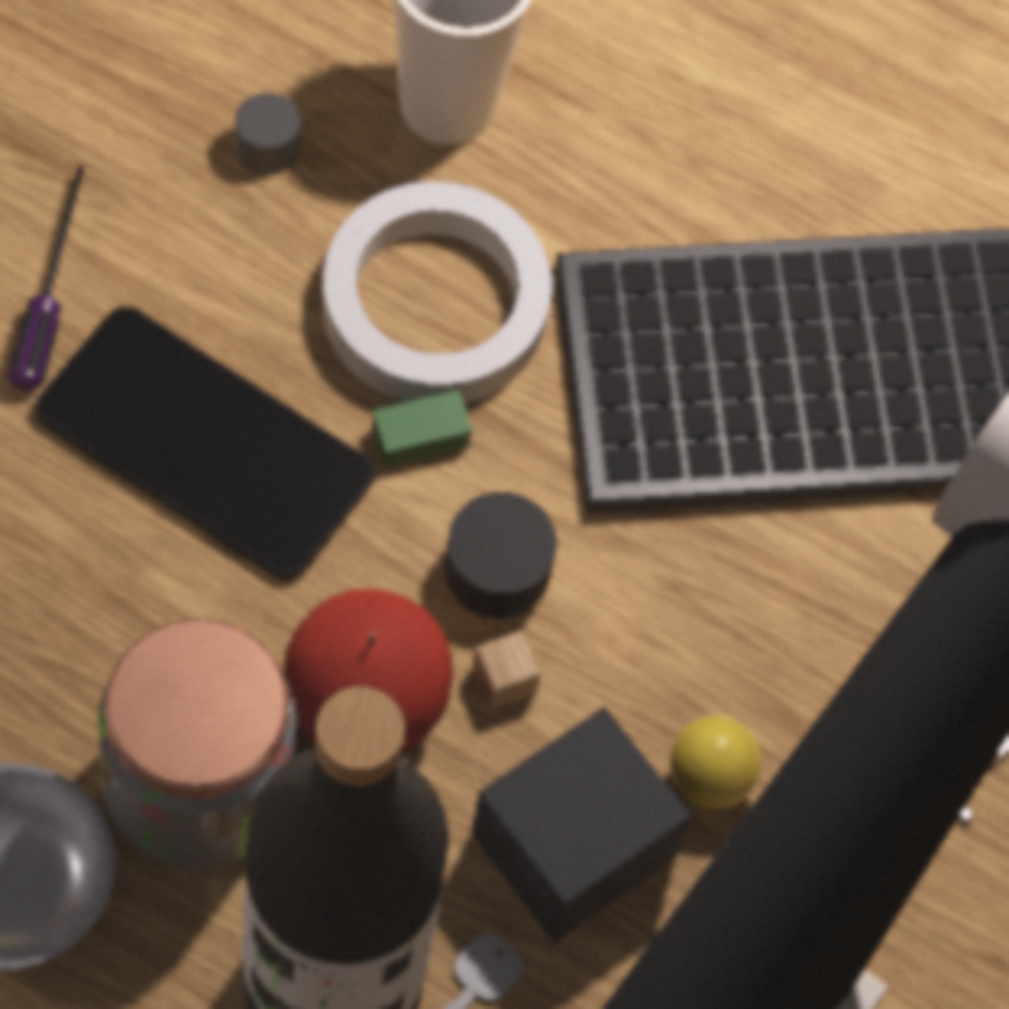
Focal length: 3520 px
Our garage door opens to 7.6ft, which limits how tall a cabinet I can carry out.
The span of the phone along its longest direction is 0.5ft.
